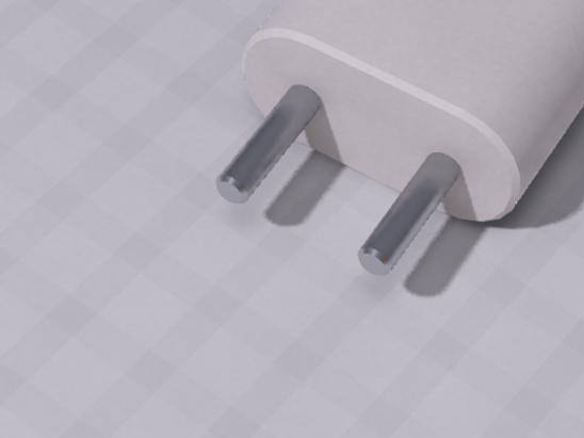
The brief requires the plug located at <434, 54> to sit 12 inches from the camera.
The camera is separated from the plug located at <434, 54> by 10 inches.
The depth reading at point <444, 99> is 10 inches.
